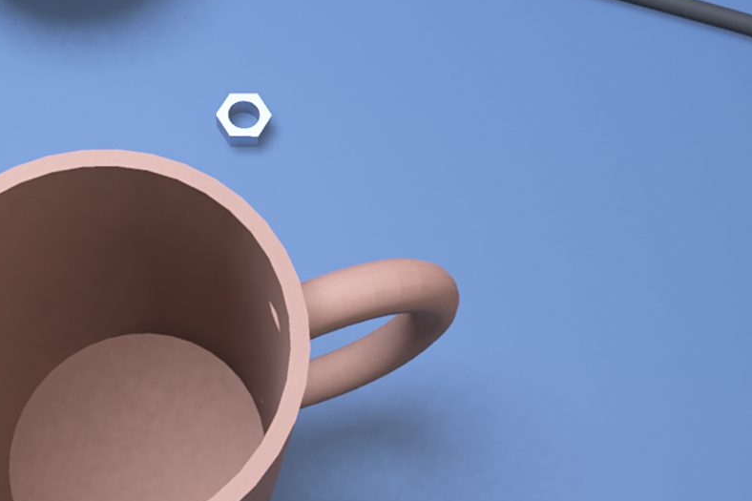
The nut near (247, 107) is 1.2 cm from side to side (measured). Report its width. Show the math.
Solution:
Physical size ≈ 1.2 cm (your figure)
So the width is 1.2 cm.
